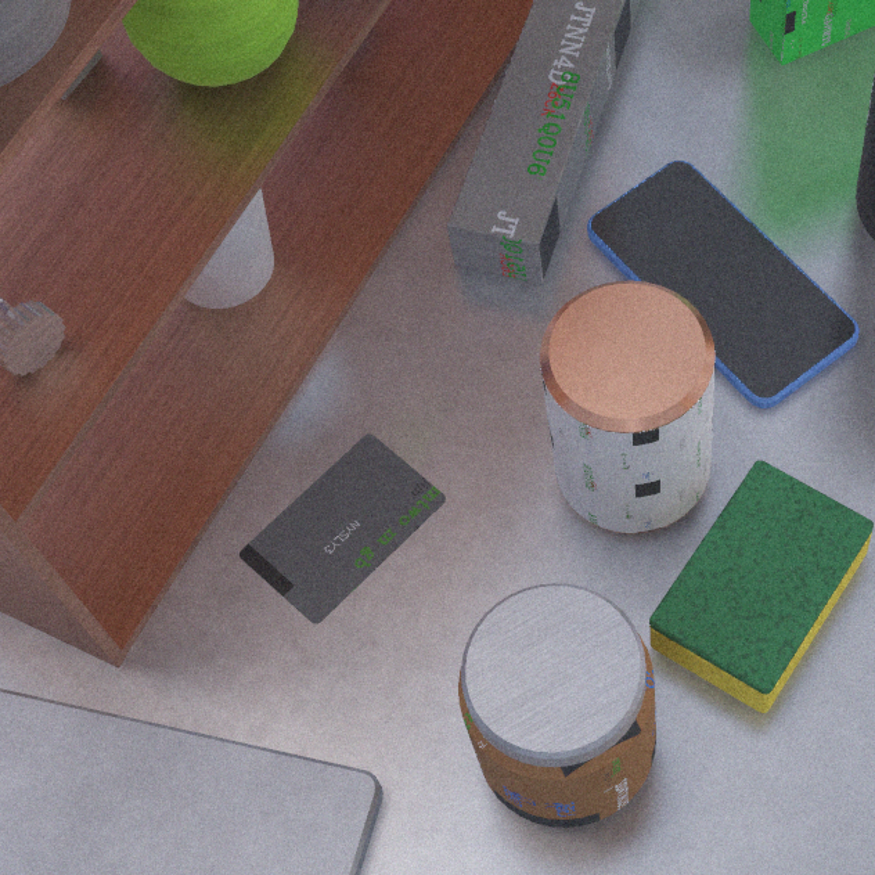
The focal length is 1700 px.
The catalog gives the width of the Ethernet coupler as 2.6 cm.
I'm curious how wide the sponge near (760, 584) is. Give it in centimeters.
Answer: Just about 6.4 cm.
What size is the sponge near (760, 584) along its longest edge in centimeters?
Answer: 9.9 cm end to end.
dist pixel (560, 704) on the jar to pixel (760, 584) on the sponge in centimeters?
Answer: It comes to 13 cm.
